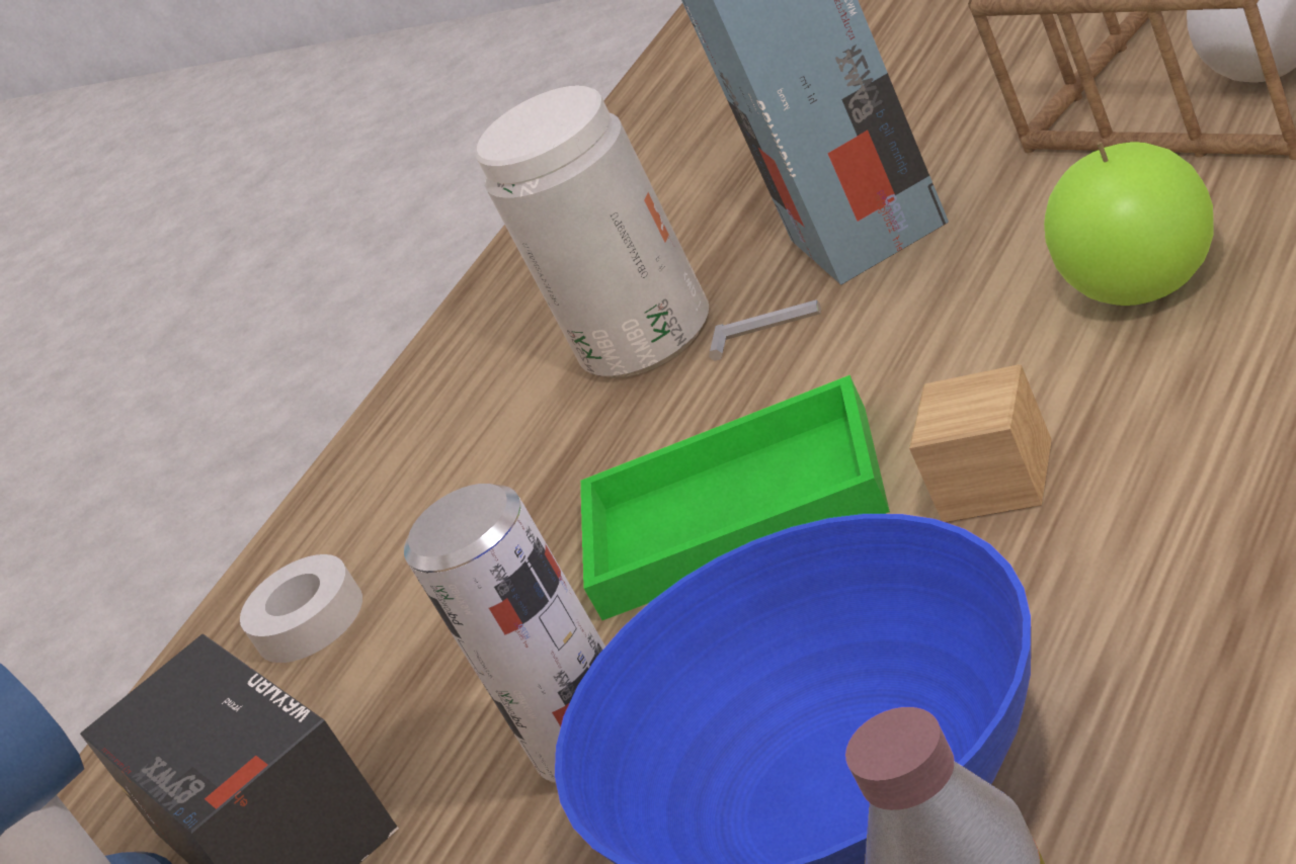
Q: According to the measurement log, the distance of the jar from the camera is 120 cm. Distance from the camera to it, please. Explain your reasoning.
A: Depth ~ 120.0 cm (from the question)
So the depth is 120.0 cm.
